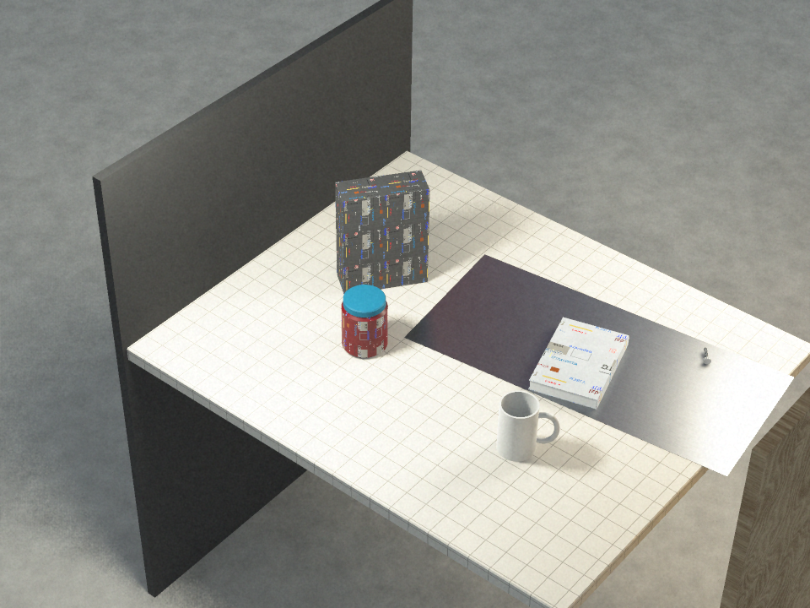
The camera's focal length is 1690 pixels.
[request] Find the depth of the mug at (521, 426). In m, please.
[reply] 2.76
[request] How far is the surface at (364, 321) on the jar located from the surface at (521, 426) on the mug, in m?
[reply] 0.36
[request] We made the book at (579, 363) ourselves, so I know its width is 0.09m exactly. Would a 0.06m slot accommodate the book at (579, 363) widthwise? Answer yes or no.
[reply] No
